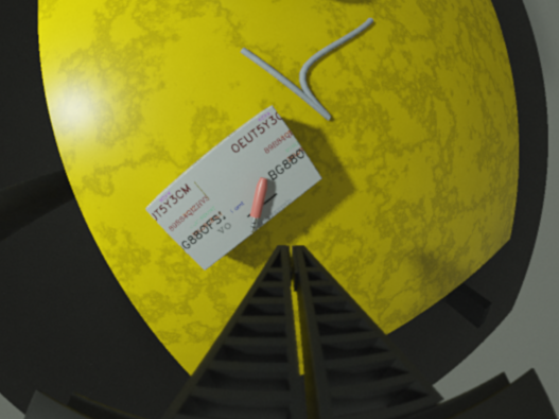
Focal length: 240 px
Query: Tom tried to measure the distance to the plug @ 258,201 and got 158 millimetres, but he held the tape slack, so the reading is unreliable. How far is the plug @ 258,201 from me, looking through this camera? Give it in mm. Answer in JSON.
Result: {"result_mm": 194}
